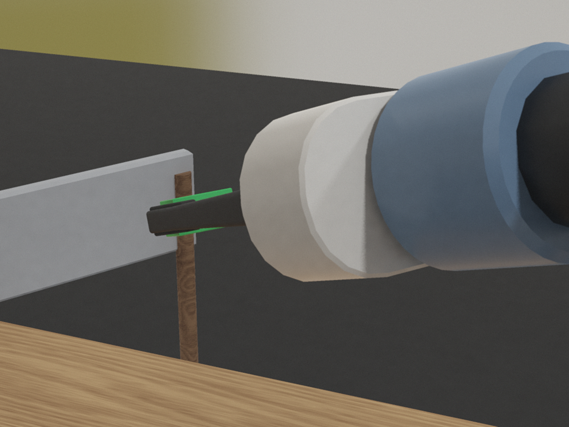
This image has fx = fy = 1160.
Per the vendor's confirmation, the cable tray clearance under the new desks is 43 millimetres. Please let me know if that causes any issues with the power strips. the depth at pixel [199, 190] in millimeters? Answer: 4110 millimetres
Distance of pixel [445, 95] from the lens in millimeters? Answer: 331 millimetres
